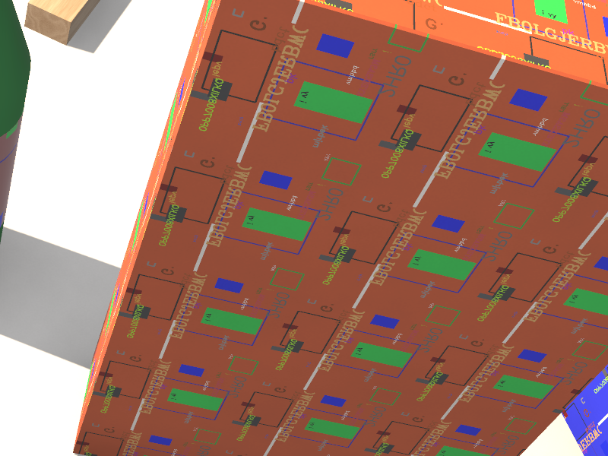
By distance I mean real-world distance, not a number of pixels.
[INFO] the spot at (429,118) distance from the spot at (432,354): 5.1 inches.
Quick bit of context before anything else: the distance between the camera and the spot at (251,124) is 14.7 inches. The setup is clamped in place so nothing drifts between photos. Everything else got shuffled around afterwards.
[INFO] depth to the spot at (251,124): 14.7 inches.
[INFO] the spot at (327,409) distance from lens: 19.9 inches.
